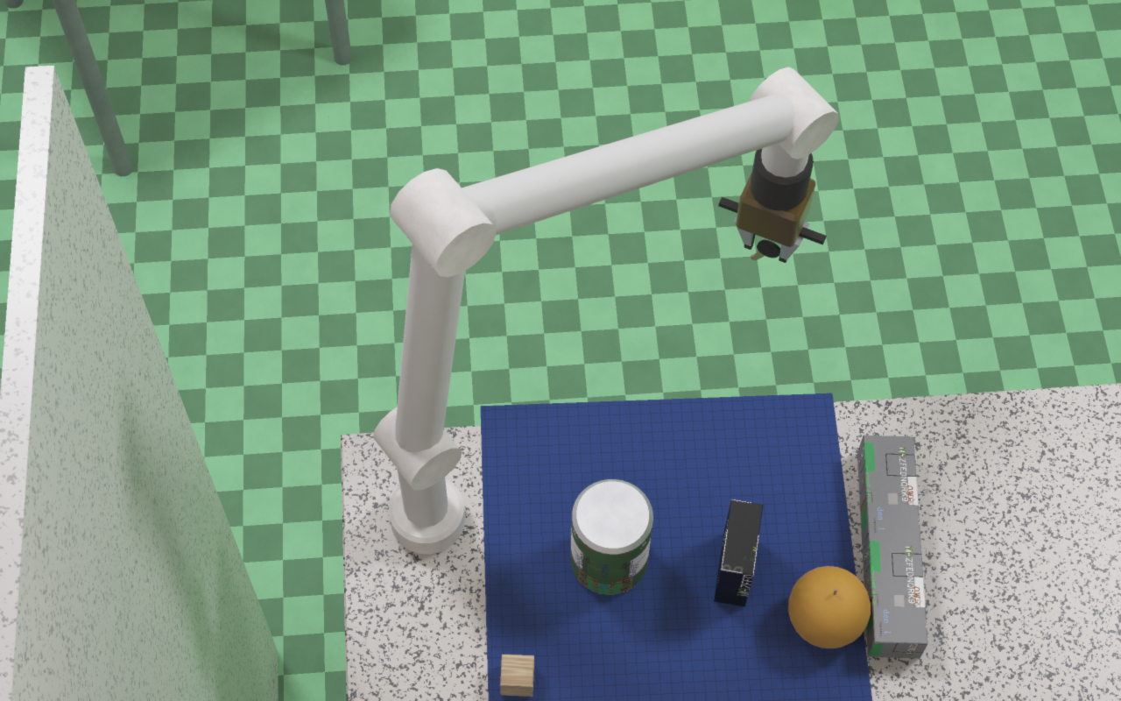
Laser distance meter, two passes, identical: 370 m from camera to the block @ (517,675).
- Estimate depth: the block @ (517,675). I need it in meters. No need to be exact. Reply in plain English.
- 370 m can't be right. It looks like about 1.7 m.
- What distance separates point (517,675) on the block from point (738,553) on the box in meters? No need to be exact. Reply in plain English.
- It comes to 0.2 m.
